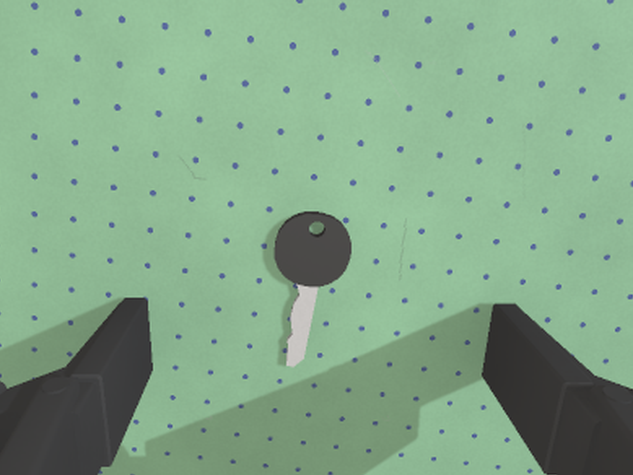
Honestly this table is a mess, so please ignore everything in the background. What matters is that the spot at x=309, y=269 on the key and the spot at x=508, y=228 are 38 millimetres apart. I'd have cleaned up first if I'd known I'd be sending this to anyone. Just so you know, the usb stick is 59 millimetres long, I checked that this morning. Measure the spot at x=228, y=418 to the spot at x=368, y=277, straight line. ~43 millimetres
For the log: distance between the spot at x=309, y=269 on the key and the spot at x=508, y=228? 38 millimetres
